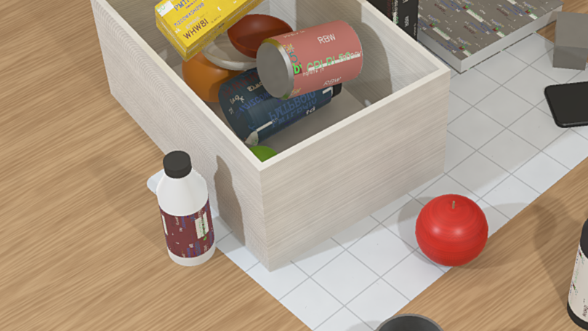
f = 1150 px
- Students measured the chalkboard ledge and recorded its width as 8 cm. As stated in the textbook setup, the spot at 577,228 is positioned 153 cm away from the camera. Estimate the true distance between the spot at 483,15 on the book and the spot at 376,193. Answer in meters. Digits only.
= 0.42
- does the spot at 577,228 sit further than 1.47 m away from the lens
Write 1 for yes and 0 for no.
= 1
